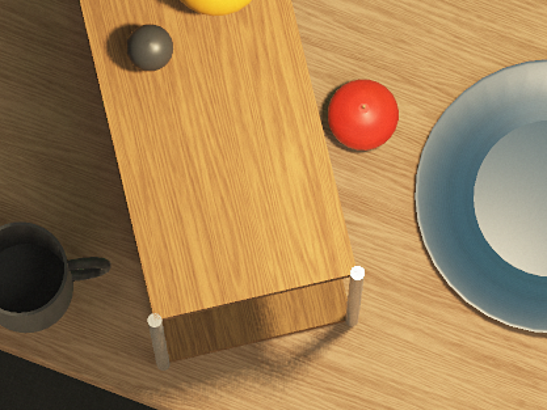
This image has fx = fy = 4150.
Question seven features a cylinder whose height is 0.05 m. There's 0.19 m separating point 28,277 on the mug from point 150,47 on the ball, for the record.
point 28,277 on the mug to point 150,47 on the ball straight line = 0.19 m
